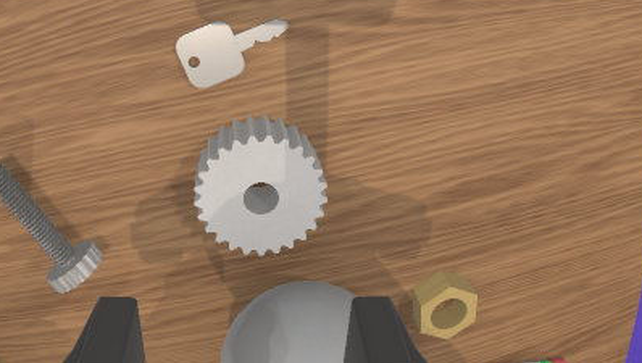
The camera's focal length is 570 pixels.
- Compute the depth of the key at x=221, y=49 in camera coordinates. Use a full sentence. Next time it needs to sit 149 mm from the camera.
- In camera coordinates, the key at x=221, y=49 has a depth of 188 mm.
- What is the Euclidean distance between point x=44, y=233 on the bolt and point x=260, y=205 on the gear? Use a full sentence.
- The distance from point x=44, y=233 on the bolt to point x=260, y=205 on the gear is 83 mm.
